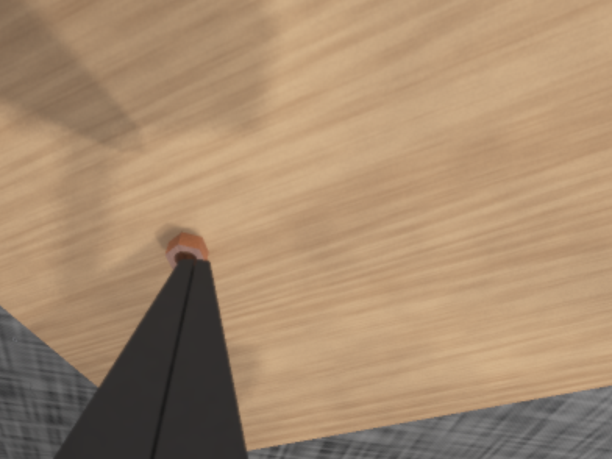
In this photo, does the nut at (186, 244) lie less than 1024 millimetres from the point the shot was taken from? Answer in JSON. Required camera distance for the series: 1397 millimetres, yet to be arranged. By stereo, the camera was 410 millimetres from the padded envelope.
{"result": true}
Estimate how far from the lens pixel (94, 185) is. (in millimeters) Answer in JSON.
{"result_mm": 163}
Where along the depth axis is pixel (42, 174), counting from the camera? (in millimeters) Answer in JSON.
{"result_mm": 160}
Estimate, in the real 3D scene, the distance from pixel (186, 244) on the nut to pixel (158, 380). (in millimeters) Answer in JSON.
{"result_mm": 73}
